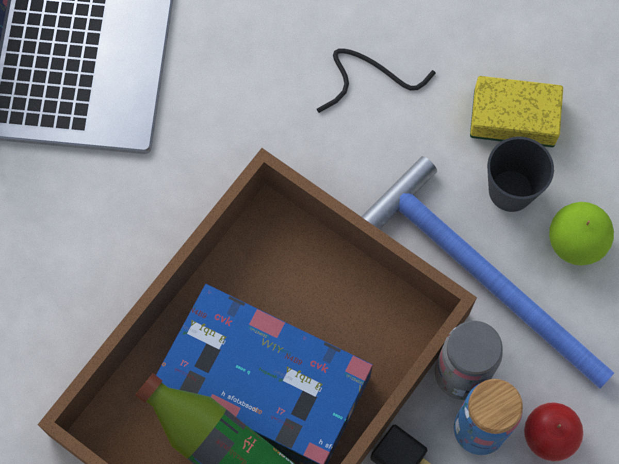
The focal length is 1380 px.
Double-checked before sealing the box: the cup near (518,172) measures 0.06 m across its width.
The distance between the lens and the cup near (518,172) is 1.26 m.
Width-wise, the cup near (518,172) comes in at 0.06 m.
